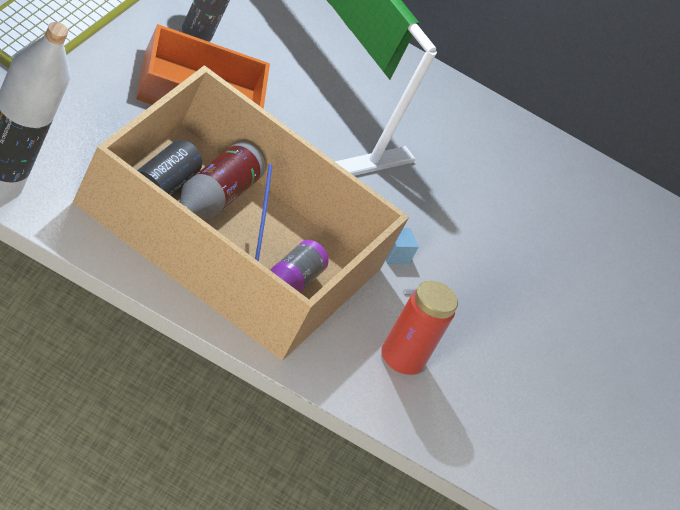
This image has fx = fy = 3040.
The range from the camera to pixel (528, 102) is 5.13 m.
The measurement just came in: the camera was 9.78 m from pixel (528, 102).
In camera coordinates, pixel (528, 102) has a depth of 9.78 m.
